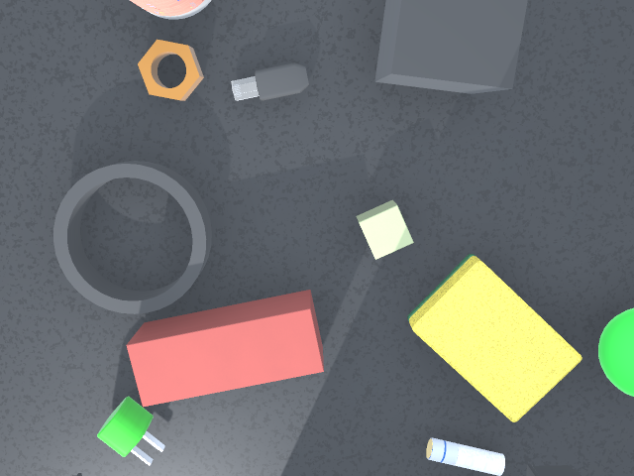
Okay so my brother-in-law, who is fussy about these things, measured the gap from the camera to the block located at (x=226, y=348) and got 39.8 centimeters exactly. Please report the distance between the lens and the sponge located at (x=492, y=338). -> 41.7 centimeters
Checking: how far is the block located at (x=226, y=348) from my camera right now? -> 39.8 centimeters
